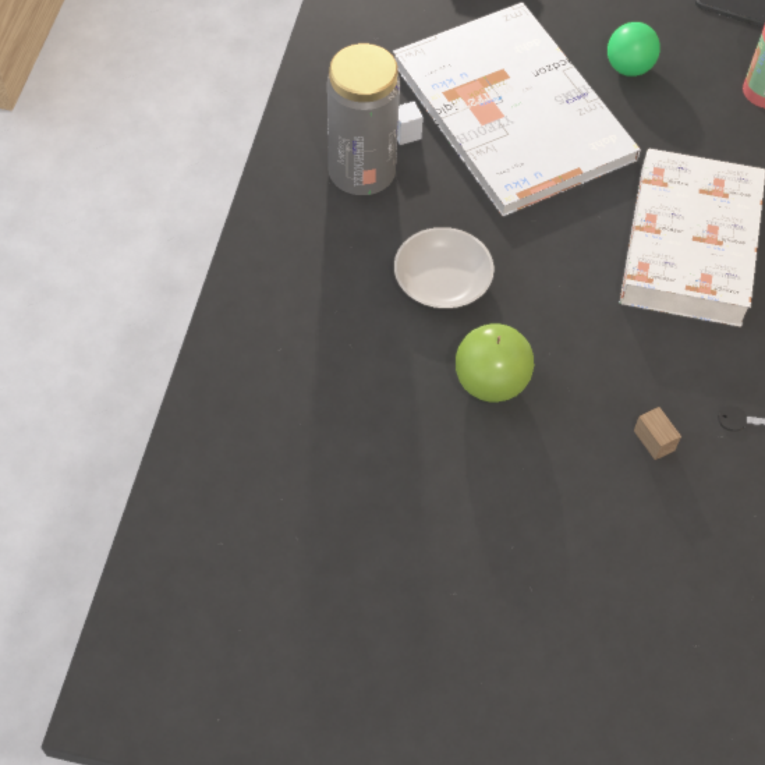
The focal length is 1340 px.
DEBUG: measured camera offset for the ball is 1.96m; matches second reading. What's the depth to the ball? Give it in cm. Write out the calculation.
Depth ≈ 196.0 cm (your figure)
So the depth is 196.0 cm.
